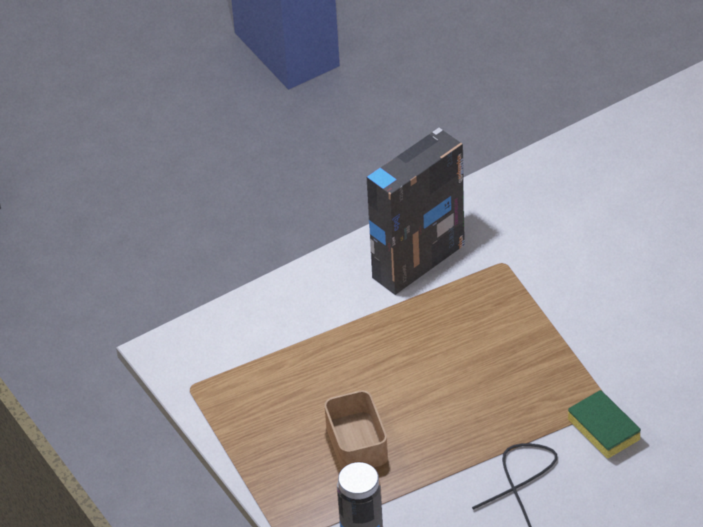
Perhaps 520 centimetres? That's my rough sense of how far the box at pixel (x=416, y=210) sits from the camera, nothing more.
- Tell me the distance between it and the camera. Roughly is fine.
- Maybe 421 centimetres.
